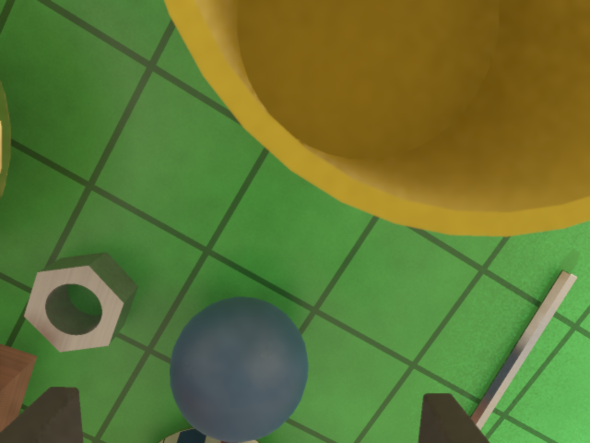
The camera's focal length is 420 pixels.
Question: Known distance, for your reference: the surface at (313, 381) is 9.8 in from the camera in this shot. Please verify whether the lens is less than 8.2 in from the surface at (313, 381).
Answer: no

